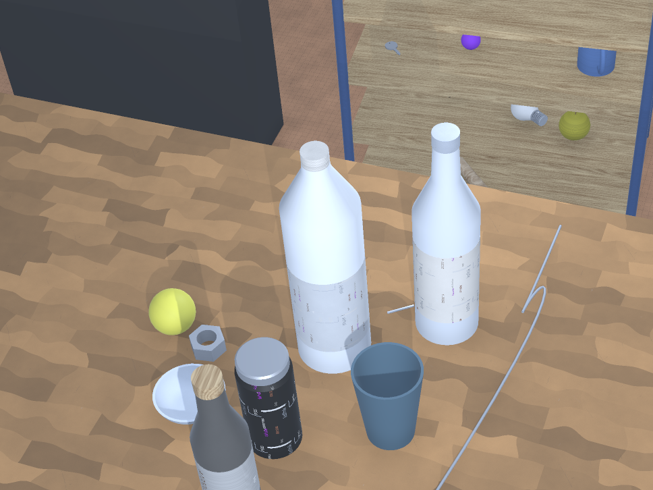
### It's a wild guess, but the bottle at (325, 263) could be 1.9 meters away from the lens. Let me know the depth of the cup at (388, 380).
Its depth is about 1.42 meters.

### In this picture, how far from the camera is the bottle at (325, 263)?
1.37 meters.

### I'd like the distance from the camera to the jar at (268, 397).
It's 1.34 meters away.

